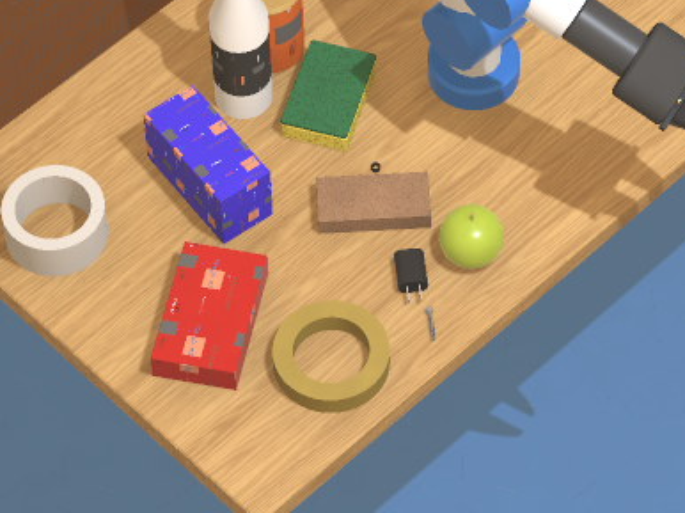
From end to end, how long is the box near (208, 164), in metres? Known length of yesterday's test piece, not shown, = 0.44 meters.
0.15 meters
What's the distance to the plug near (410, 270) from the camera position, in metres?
3.34 meters
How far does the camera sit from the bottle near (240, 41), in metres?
3.36 meters
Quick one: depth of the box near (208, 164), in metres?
3.34 meters
